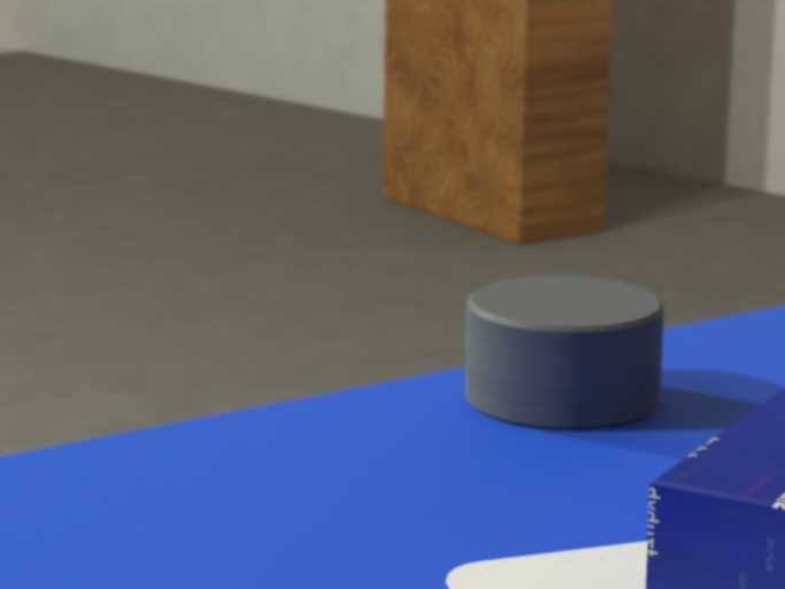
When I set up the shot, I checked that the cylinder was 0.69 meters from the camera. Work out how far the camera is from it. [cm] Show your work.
Distance from the camera = 69.0 cm (as stated)
There's nothing to calculate: the depth is 69.0 cm.
